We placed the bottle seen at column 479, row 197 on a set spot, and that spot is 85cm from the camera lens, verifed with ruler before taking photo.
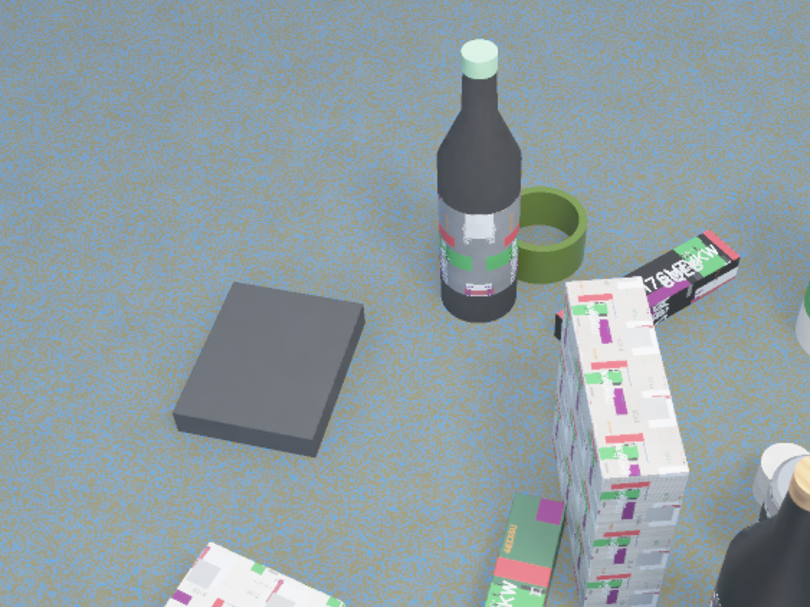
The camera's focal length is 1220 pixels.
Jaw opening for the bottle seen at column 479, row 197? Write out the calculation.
Depth ~ 85.0 cm, as given
Edges: (438, 181), (520, 181)
Apparent span = 520 - 438 = 82 px
Actual span = depth * apparent span / focal length = 85.0 * 82 / 1220 = 5.7 cm
